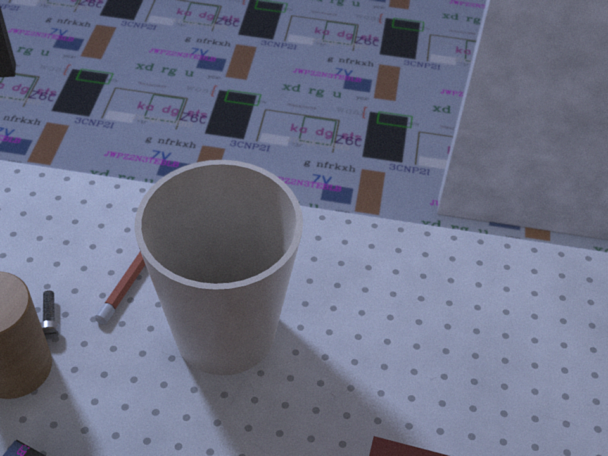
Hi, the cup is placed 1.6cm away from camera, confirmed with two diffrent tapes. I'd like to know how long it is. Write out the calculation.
1.6cm can't be right, so I'll go by the picture.
Distance from the camera ≈ 43.3 cm
Endpoints: (194, 162), (267, 352)
Size in pixels = √((267 - 194)² + (352 - 162)²) = 204 px
Focal length ≈ 880 px
Physical size = distance from the camera × size in pixels / focal length = 43.3 × 204 / 880 = 10.0 cm
